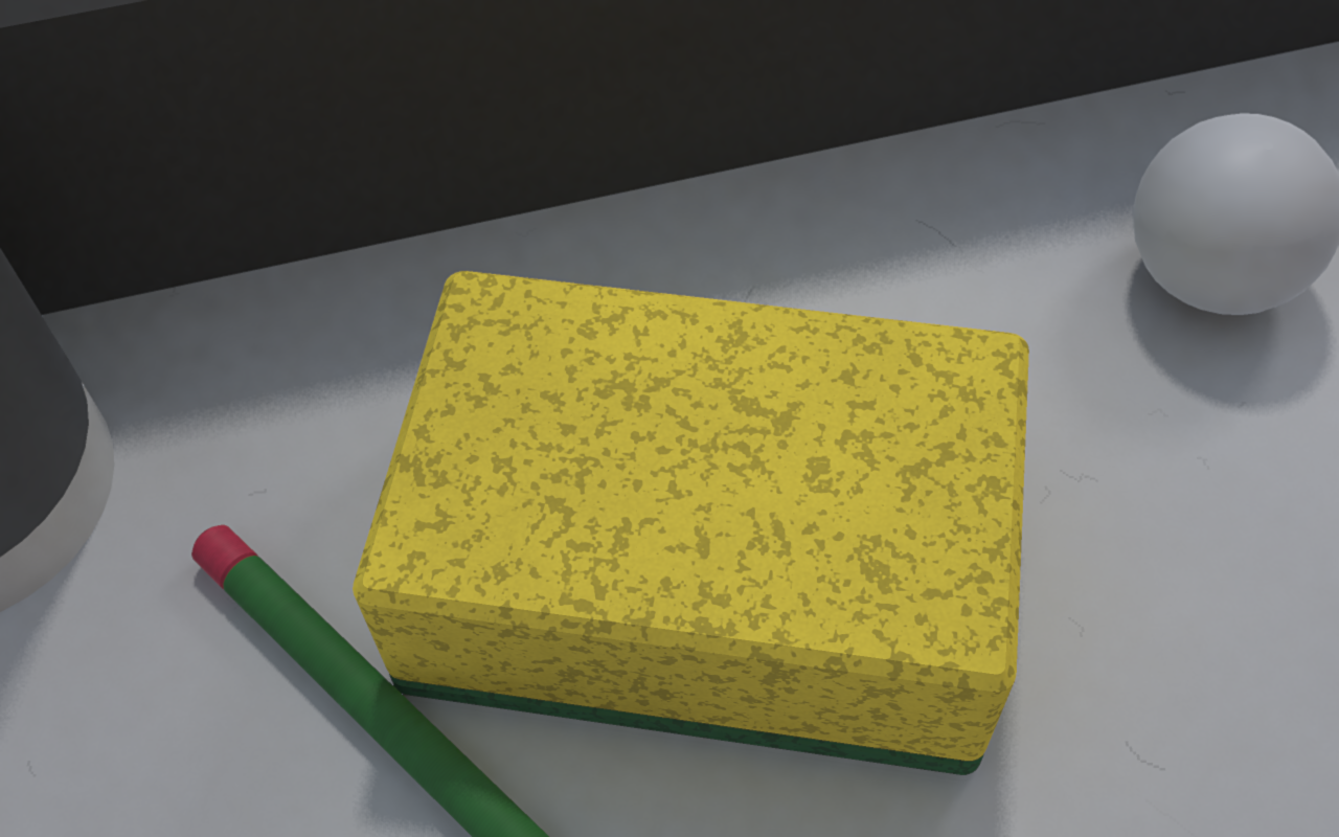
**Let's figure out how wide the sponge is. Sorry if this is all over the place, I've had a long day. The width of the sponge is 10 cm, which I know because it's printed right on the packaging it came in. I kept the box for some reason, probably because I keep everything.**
Edge to edge, the sponge spans 10 cm.

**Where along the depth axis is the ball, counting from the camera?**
The range from the camera to the ball is 27.3 cm.

